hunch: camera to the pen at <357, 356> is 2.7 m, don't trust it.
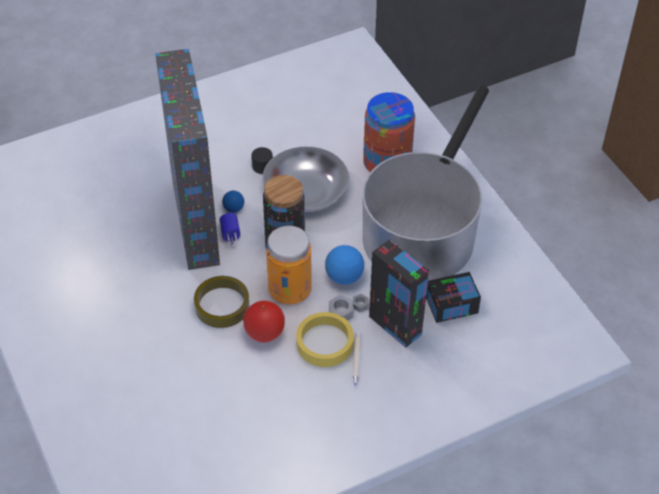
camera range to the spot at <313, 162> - 2.25 m
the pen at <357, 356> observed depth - 1.98 m
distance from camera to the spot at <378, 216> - 2.18 m
